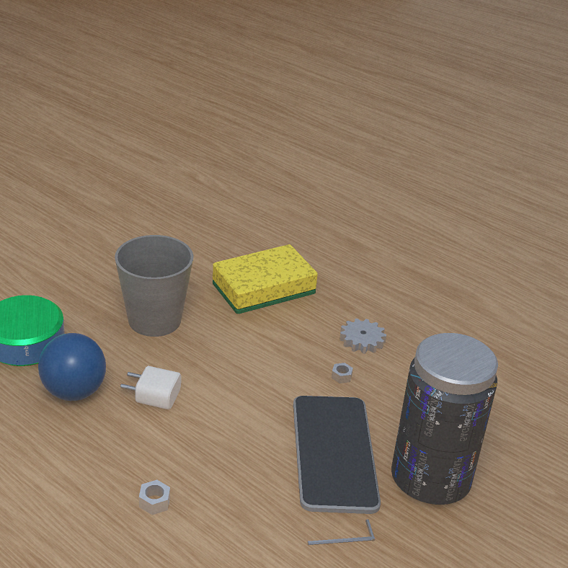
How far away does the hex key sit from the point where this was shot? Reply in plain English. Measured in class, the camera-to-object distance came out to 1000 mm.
It's 1000 mm.
